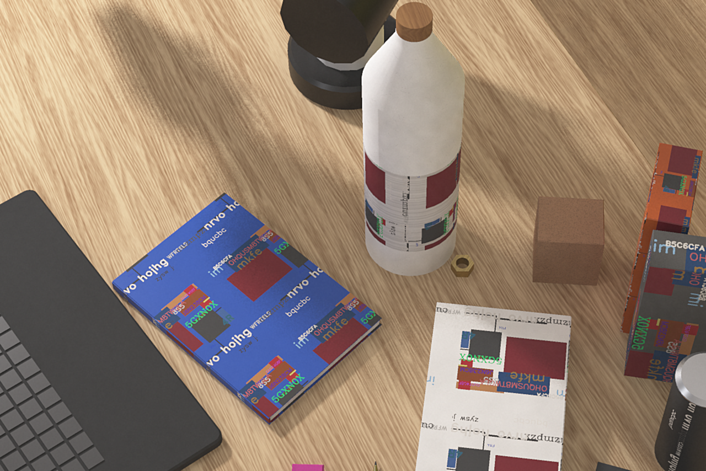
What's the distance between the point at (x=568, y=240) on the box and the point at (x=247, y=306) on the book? About 30 centimetres.
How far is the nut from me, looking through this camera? About 151 centimetres.
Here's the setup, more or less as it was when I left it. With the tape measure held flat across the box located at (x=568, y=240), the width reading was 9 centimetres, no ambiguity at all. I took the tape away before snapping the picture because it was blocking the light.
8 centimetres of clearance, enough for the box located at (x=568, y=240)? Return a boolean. False
